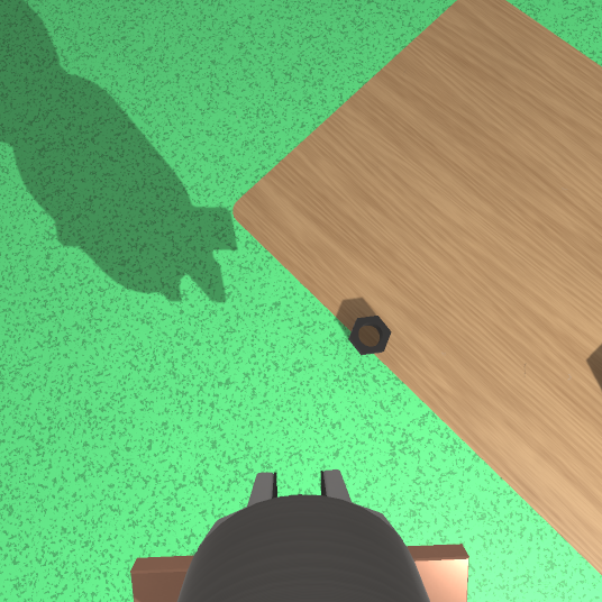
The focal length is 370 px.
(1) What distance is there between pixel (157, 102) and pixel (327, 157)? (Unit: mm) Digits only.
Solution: 157
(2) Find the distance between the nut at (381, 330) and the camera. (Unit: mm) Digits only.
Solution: 265
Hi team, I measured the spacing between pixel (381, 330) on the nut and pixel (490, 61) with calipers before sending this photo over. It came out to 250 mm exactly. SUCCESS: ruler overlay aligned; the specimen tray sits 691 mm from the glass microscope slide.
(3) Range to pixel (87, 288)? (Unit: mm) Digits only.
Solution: 290
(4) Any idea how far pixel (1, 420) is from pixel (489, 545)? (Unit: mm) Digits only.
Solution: 350
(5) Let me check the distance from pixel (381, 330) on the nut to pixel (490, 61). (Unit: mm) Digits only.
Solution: 250
